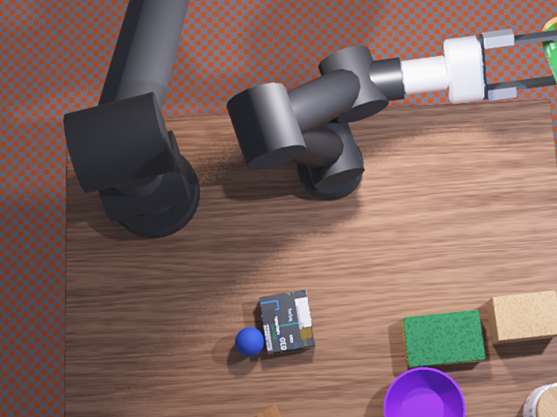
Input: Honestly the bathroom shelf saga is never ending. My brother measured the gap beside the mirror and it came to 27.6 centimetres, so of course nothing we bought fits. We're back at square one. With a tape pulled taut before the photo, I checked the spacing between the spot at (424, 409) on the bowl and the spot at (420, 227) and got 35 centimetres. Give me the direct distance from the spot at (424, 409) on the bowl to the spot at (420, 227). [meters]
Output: 0.35 metres
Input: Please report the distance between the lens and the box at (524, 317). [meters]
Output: The camera is 1.89 metres from the box at (524, 317).
